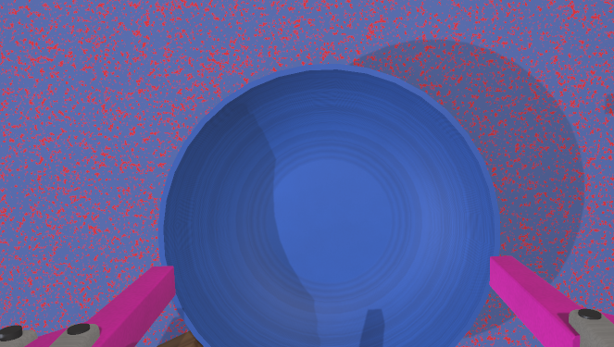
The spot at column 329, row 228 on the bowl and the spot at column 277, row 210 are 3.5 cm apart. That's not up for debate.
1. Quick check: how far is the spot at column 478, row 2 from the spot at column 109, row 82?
Straight line: 23.8 cm.
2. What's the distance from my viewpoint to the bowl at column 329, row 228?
31.5 cm.
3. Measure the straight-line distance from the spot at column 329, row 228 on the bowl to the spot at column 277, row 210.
It's 3.5 cm.
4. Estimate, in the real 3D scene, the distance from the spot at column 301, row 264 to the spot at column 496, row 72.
I get 17.4 cm.
